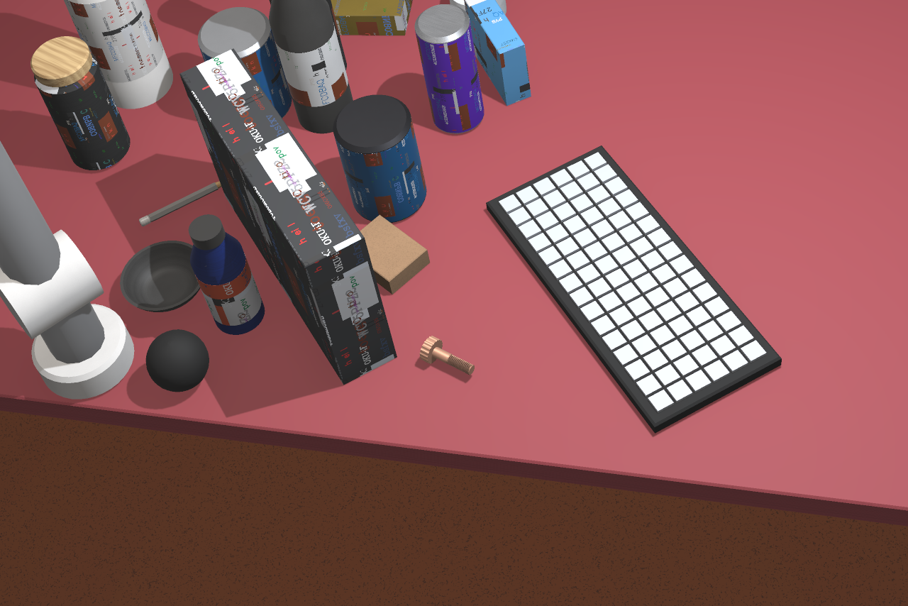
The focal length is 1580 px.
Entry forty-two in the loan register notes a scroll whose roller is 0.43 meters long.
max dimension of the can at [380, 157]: 0.12 meters
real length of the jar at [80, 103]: 0.14 meters
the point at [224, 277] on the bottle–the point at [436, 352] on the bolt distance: 0.2 meters
